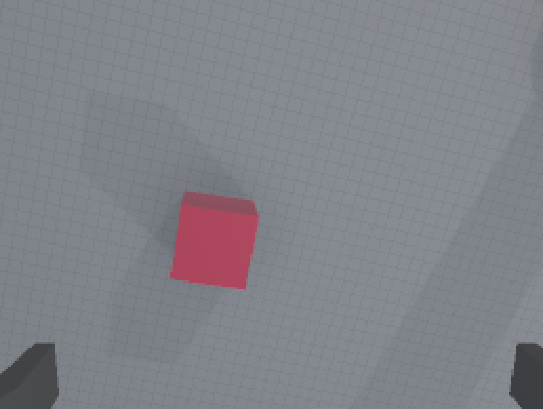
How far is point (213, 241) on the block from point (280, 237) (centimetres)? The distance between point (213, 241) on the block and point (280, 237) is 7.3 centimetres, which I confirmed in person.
7.3
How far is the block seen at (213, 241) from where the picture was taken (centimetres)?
32.4
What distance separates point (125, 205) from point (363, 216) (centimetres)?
17.9
